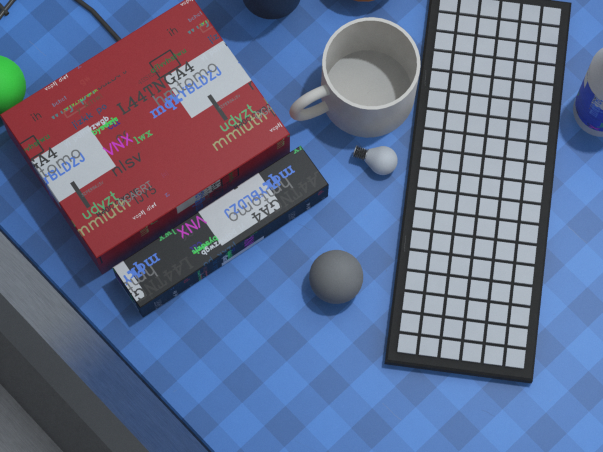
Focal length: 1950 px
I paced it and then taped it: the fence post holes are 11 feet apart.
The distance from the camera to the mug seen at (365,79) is 6 feet.
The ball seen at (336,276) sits 6 feet from the camera.
